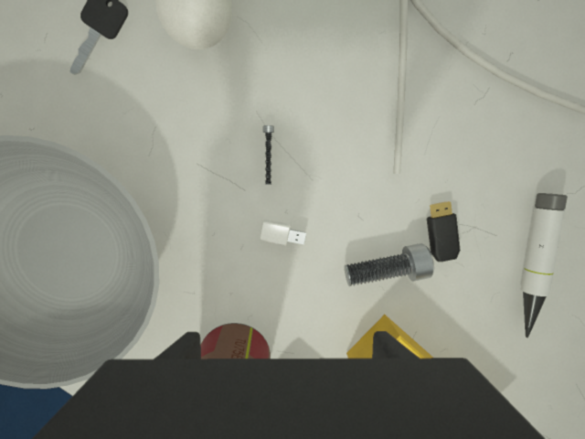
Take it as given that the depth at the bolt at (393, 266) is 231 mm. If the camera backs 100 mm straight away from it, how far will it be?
331 mm
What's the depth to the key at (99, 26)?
roughly 216 mm
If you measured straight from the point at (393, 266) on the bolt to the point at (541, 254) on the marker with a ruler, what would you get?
roughly 106 mm
